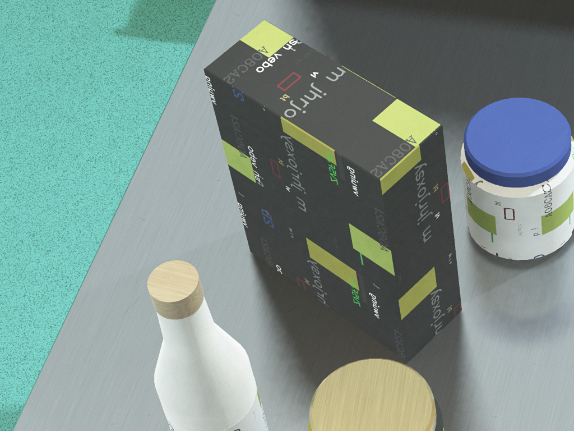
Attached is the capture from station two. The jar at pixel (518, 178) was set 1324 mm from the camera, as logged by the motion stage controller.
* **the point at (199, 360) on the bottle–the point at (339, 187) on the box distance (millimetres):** 182
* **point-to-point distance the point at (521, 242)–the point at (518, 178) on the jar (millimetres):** 76
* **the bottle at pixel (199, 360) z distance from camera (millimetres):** 1142
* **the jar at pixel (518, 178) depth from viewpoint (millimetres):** 1324
